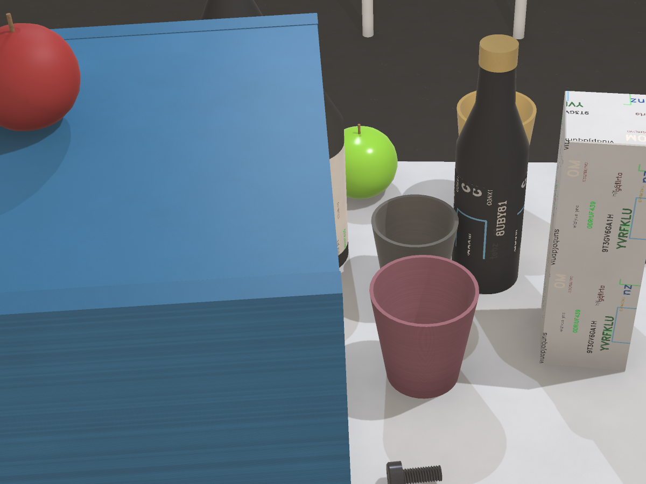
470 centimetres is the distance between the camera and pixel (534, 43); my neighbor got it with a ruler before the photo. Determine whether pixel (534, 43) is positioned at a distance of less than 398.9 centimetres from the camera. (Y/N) N.
